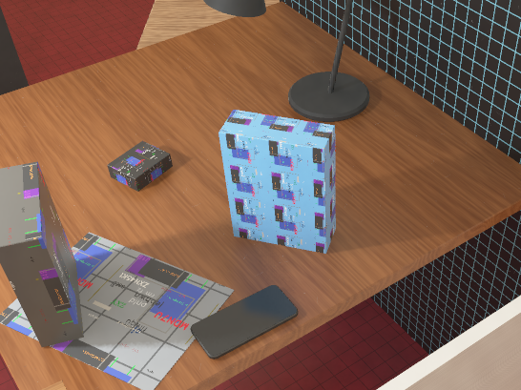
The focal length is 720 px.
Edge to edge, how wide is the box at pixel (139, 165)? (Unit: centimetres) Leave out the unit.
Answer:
9.5
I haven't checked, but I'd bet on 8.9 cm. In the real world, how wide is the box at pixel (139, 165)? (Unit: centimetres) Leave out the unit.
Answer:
9.5
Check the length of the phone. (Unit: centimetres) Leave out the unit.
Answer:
14.7
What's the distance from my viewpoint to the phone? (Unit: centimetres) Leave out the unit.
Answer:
105.7
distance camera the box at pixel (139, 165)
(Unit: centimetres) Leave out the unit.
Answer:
127.6
